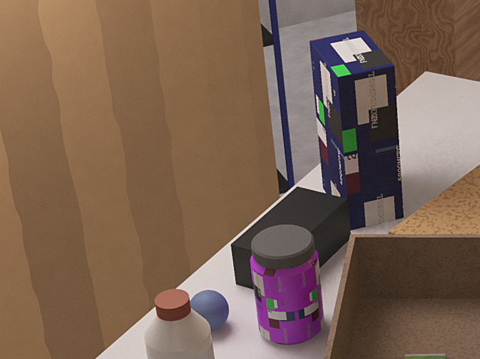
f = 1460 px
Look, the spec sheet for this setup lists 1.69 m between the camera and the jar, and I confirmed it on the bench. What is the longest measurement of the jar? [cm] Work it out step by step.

Distance from the camera: about 169.0 cm (from the question)
Edges: (280, 224), (292, 344)
Apparent size = sqrt((292 - 280)^2 + (344 - 224)^2) = 121 px
True size = distance from the camera * apparent size / focal length = 169.0 * 121 / 1460 = 14.0 cm
